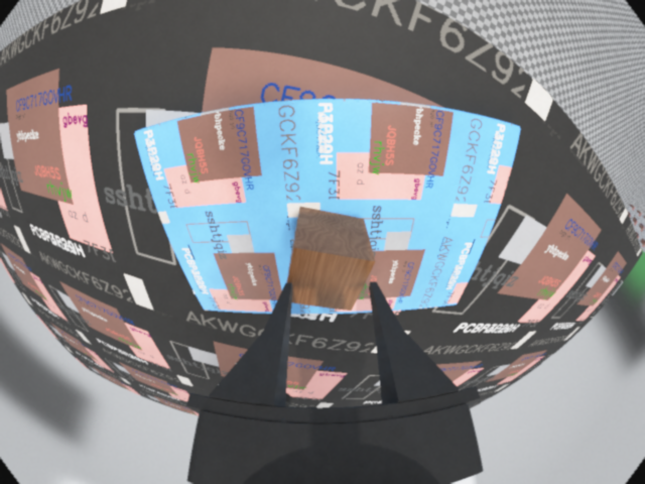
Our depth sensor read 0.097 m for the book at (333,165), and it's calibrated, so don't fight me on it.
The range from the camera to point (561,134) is 0.082 m.
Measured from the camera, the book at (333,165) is 0.097 m away.
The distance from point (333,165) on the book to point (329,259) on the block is 0.039 m.
